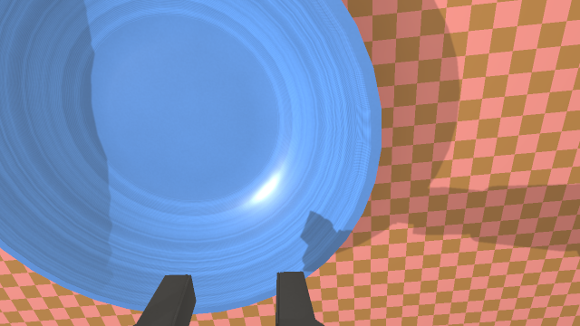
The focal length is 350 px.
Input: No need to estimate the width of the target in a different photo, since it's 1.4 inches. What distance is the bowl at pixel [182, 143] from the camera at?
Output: 5.3 inches.
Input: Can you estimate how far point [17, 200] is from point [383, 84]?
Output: 5.4 inches.
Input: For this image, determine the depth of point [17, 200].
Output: 4.8 inches.
